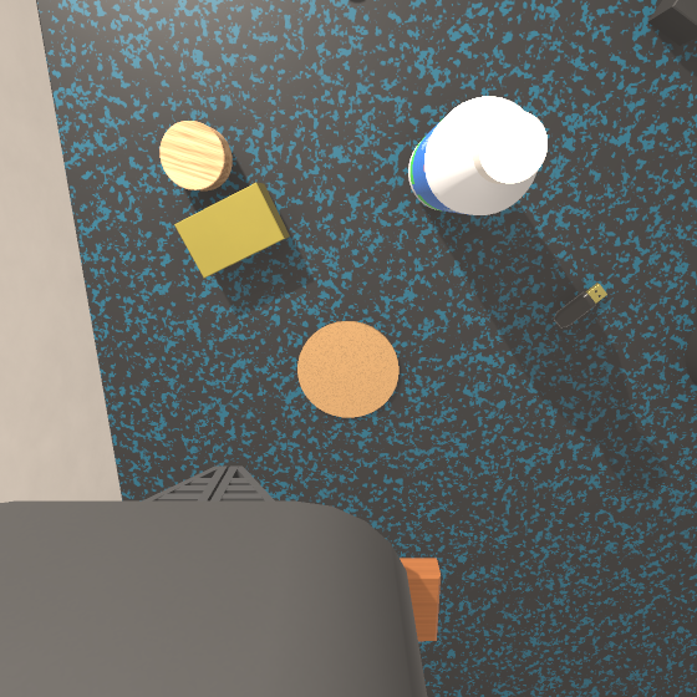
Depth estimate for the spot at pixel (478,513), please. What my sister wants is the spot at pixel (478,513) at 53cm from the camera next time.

47.1cm.

